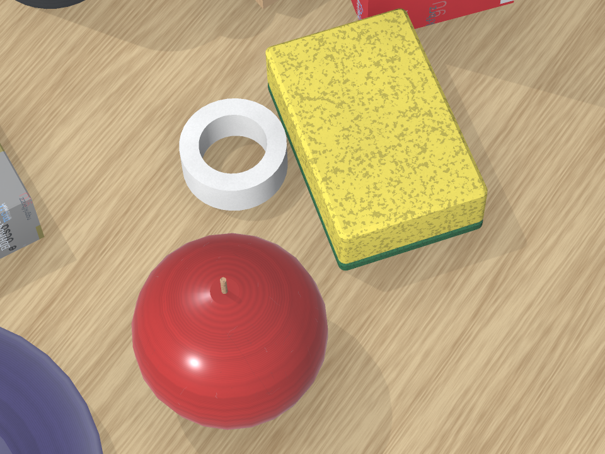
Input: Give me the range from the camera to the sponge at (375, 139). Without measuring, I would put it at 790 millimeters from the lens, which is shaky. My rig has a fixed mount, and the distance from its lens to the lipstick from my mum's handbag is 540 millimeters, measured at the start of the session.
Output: 763 millimeters
